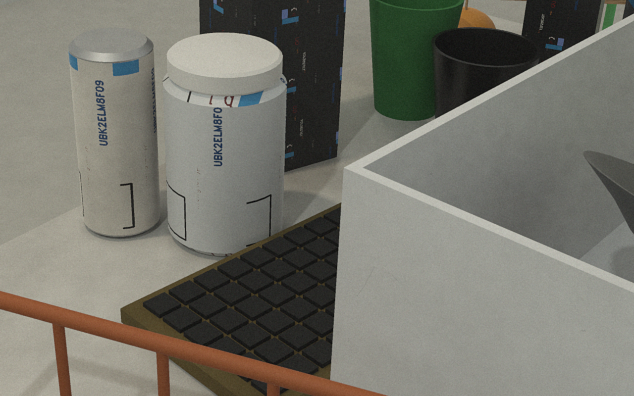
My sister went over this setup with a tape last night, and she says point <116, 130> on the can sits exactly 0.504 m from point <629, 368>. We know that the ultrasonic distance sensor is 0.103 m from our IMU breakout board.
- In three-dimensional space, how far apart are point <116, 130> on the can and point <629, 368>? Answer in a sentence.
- Between point <116, 130> on the can and point <629, 368>, the distance is 0.504 m.
